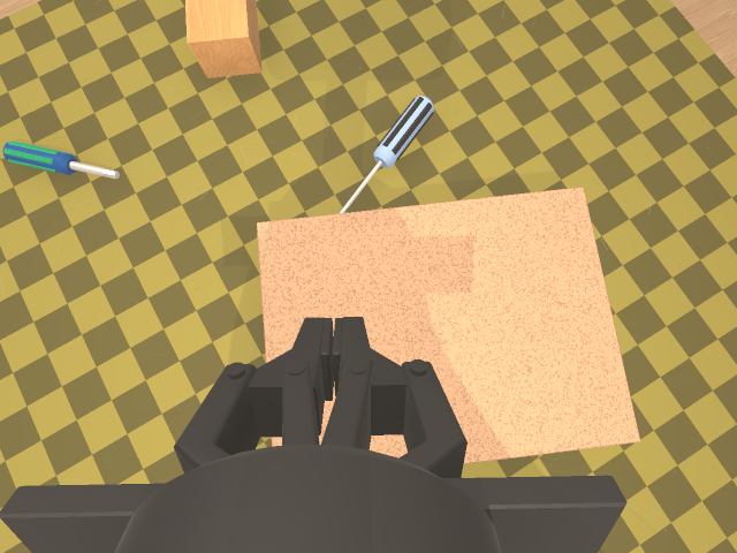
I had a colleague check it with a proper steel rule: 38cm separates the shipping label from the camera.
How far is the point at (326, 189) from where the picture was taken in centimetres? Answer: 35.9cm
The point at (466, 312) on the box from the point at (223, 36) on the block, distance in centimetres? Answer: 30cm
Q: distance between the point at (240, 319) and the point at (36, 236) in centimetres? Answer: 19.5cm
